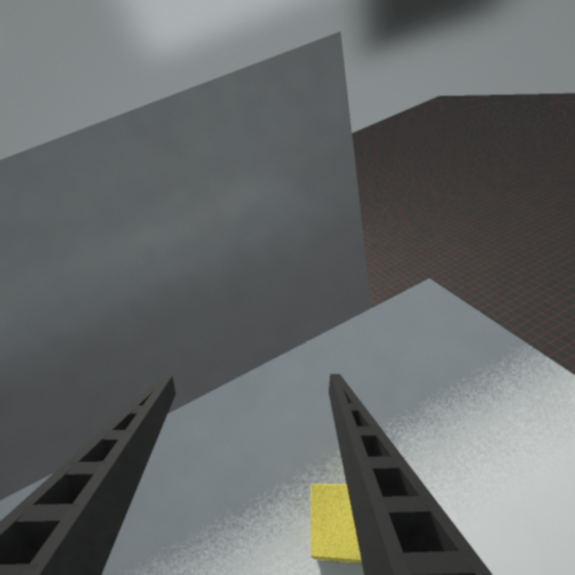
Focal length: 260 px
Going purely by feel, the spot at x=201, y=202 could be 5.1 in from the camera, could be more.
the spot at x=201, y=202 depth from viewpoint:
21.2 in
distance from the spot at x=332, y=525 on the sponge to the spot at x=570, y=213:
98.3 in
